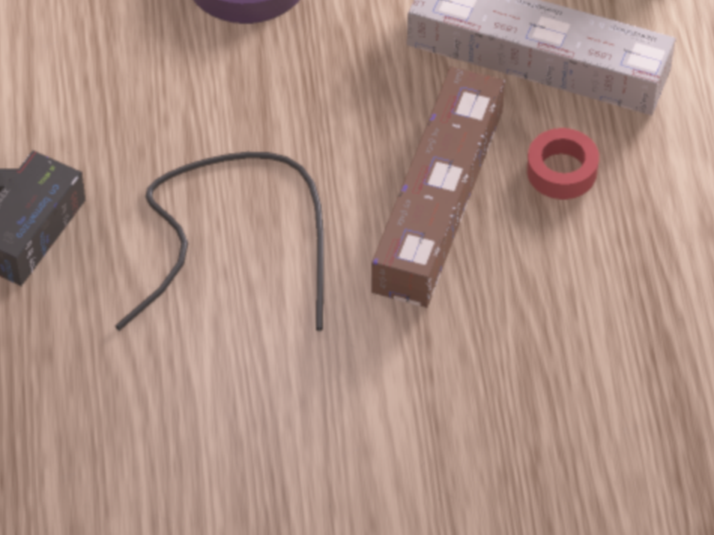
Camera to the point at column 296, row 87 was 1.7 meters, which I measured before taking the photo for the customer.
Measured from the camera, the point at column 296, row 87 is 1.7 meters away.
